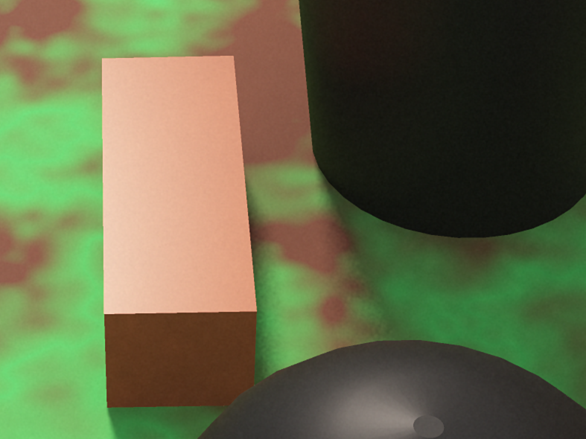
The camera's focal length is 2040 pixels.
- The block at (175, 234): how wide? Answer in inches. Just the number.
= 0.9
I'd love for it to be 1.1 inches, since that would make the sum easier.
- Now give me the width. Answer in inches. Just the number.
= 0.9
